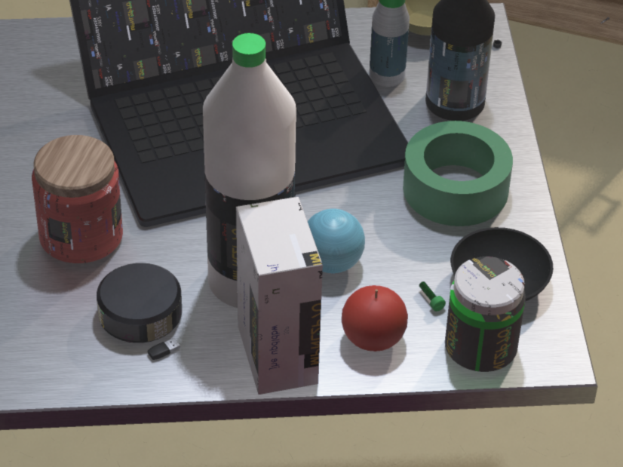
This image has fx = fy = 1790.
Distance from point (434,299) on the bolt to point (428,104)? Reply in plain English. It's about 0.31m.
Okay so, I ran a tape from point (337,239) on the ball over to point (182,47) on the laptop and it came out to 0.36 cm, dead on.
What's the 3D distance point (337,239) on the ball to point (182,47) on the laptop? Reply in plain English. About 0.36m, going by the photo. Is 0.36 cm a typo?
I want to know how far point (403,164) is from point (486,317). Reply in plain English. I get 0.31m.
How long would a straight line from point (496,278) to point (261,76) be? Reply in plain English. It's about 0.3m.
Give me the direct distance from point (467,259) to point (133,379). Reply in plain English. It comes to 0.37m.
